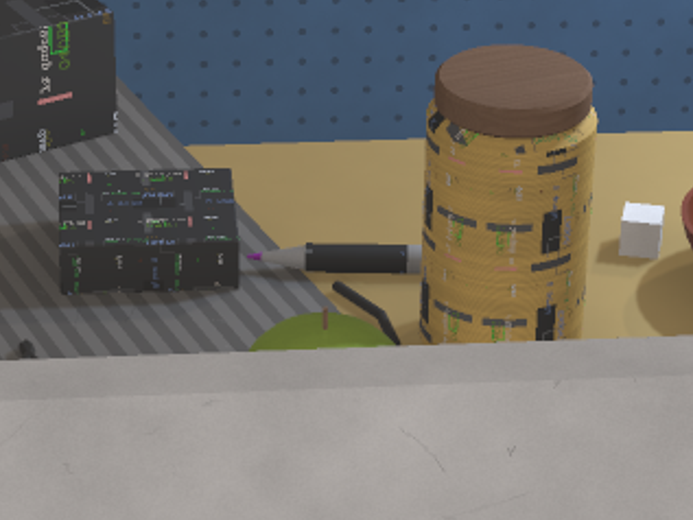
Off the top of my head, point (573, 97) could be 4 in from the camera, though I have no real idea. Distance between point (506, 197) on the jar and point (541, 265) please 1.6 in
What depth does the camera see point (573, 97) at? 48.8 in
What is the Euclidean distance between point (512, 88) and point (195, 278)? 8.3 in
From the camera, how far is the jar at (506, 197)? 49 in
